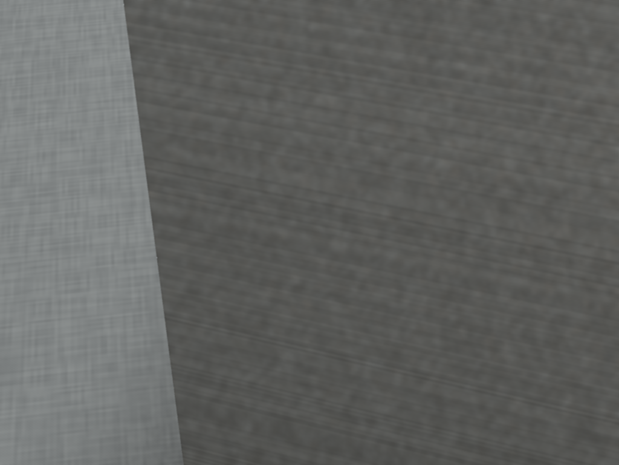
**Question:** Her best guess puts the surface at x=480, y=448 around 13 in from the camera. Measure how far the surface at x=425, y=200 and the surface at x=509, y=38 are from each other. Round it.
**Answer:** 1 in

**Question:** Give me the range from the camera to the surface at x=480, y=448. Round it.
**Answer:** 9 in

